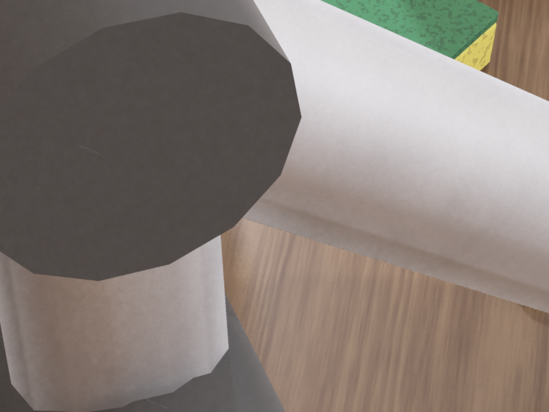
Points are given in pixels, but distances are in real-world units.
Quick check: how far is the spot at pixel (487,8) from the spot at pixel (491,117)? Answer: 39.9 cm.
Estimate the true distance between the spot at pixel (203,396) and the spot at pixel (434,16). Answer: 45.4 cm.
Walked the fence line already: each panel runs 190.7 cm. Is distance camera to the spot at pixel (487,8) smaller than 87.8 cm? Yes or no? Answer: No.
